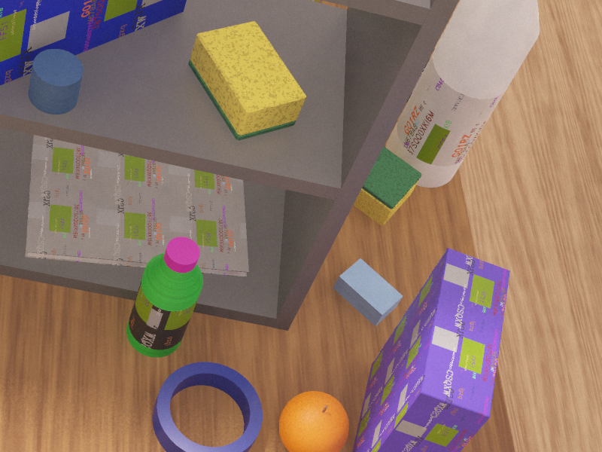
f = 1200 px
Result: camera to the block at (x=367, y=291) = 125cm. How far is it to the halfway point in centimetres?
62.5 cm
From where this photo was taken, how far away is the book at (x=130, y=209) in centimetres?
122.3 cm
